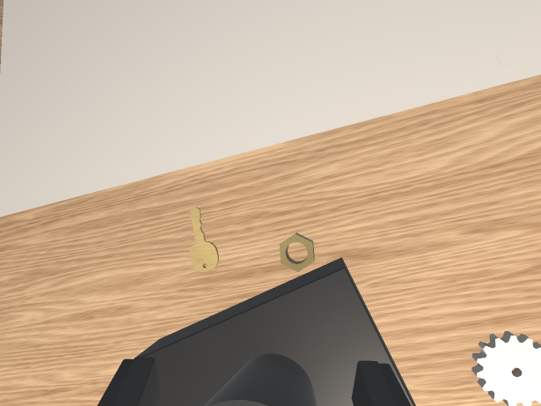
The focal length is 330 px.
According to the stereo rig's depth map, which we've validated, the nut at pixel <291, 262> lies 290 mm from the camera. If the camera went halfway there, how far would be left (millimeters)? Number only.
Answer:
145
